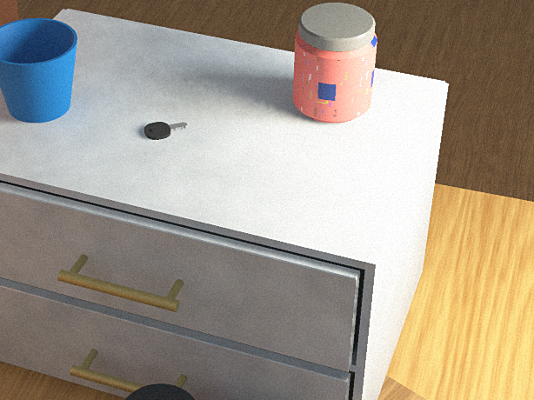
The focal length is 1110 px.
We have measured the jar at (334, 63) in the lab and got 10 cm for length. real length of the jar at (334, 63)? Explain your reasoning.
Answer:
Physical size = 10.0 cm (your figure)
So the length is 10.0 cm.
